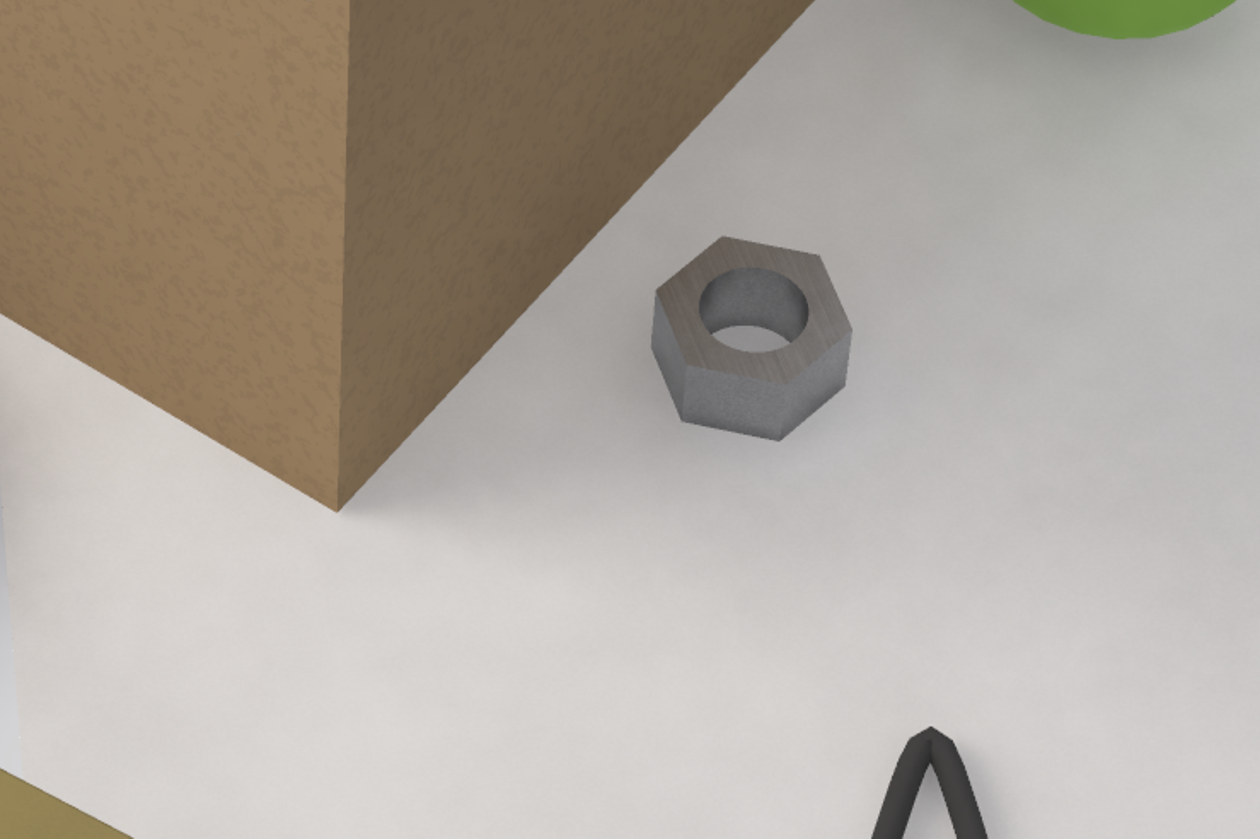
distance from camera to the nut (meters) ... 1.33
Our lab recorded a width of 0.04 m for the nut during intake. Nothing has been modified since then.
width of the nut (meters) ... 0.04
